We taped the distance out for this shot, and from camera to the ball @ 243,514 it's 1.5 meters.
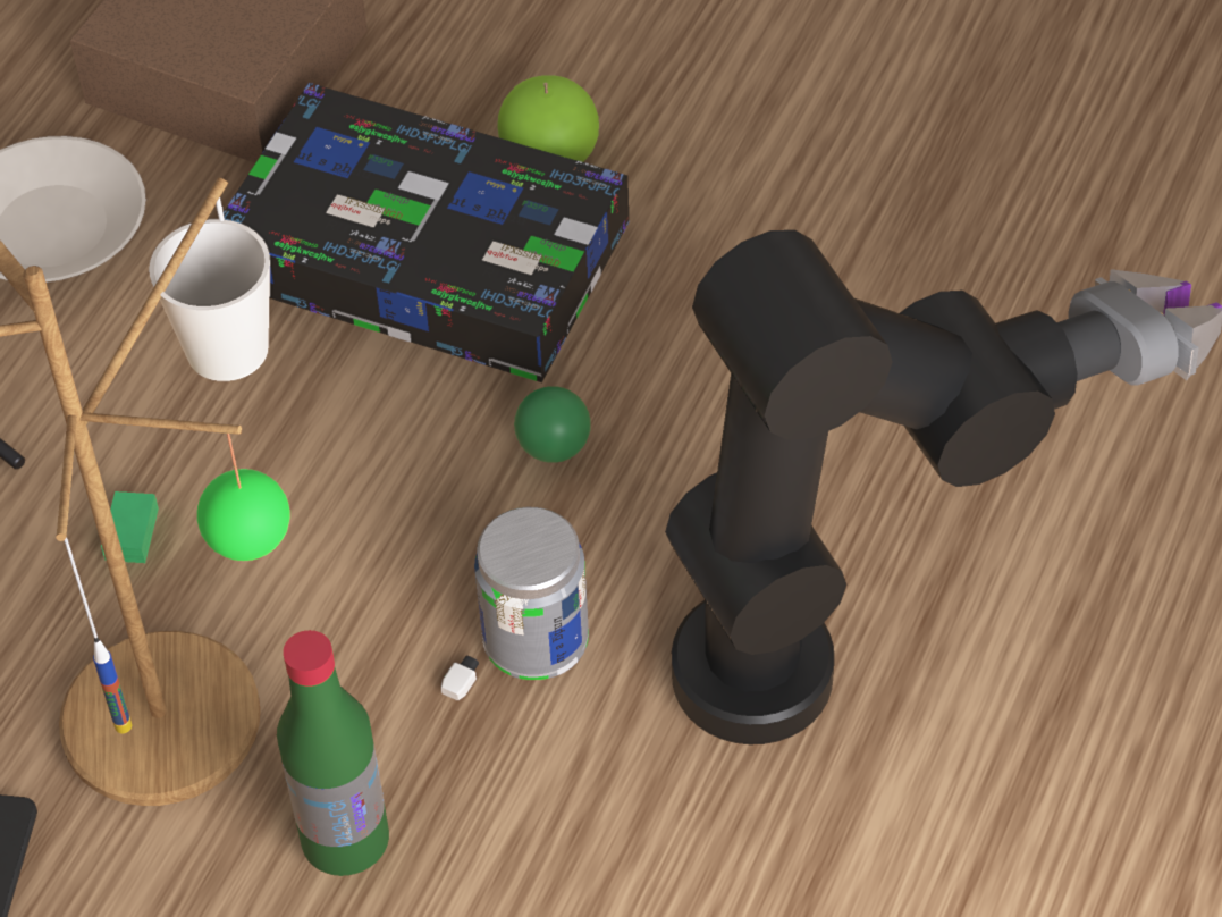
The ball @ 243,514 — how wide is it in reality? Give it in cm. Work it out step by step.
Distance = 150.0 cm (your figure)
Opposite edges: (202, 494), (284, 535)
Span in the image = √((284 − 202)² + (535 − 494)²) = 92 px
Focal length ≈ 2850 px
Physical span = distance × span in the image / focal length = 150.0 × 92 / 2850 = 4.8 cm
